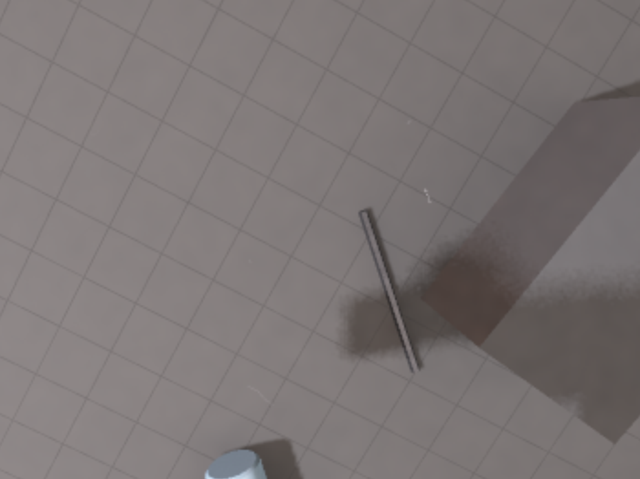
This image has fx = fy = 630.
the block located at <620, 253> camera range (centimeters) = 16.6
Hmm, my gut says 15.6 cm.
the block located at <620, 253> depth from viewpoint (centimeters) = 16.6
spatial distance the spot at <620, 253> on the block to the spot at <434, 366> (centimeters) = 7.3
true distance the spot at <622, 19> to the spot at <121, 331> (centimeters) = 18.1
